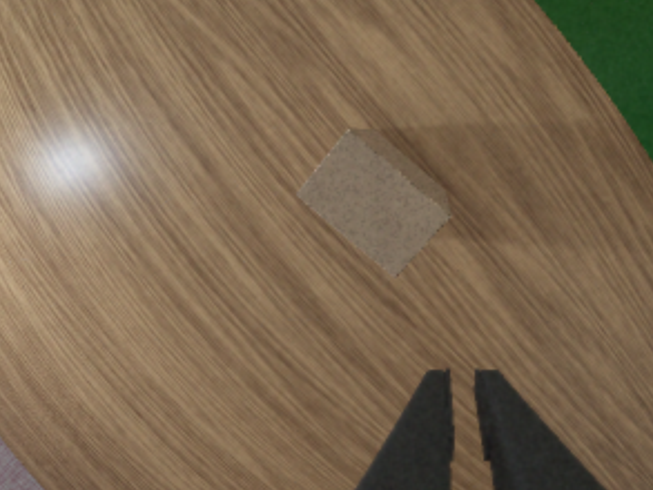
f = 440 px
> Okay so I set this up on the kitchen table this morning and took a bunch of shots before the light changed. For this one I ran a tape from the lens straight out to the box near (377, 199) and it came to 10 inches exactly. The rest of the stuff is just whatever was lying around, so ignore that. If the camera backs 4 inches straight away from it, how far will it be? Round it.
14 inches.
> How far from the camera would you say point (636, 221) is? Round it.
13 inches.
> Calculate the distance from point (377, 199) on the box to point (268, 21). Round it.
8 inches.
